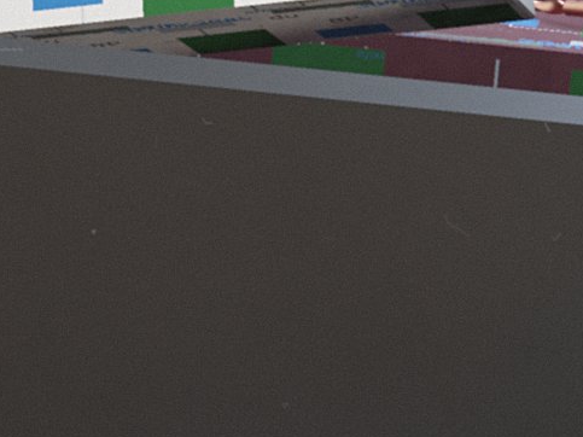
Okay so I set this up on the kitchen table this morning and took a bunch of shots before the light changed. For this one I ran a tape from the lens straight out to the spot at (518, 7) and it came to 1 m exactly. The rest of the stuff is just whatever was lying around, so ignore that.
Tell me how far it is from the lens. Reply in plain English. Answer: Based on your figure, 1 m.
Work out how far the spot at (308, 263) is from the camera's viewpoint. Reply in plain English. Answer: 0.88 m from the camera.
